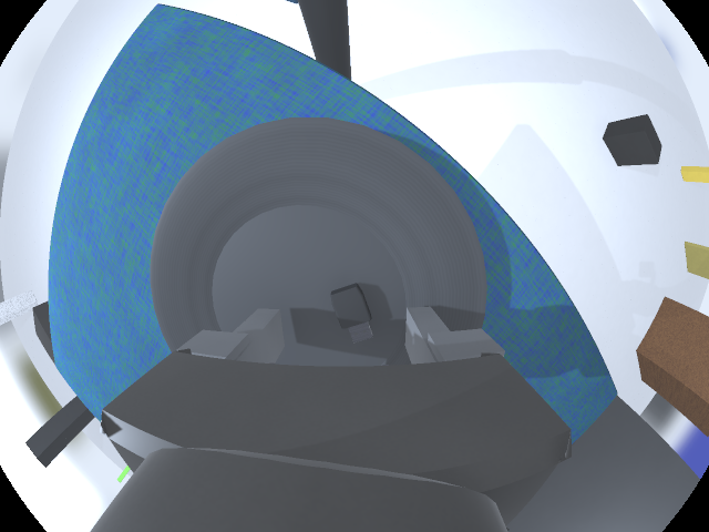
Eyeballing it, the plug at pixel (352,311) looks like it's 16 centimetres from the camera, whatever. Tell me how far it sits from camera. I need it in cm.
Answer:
~14.1 centimetres.
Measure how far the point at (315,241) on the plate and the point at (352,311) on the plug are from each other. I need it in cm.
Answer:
~4.5 centimetres.
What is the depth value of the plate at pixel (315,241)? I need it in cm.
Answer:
~14.2 centimetres.
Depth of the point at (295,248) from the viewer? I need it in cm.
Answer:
~14.3 centimetres.
